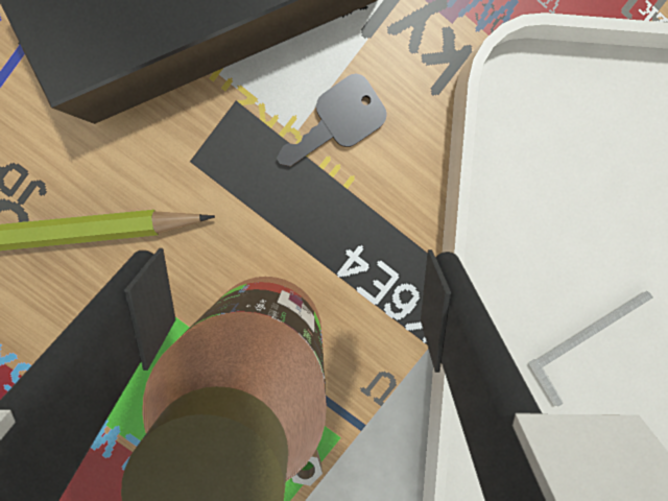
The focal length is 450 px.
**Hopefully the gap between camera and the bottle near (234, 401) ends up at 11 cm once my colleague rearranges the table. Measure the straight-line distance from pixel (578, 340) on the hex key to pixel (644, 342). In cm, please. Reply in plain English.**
In the real scene, pixel (578, 340) on the hex key and pixel (644, 342) are separated by 3.2 cm, point to point.

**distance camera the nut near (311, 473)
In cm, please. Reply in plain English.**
In camera coordinates, the nut near (311, 473) has a depth of 19.6 cm.

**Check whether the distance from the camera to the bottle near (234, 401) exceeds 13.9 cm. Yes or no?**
No.

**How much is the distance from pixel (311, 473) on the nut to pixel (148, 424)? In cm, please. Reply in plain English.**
Going straight from pixel (311, 473) on the nut to pixel (148, 424) covers 11.2 cm.

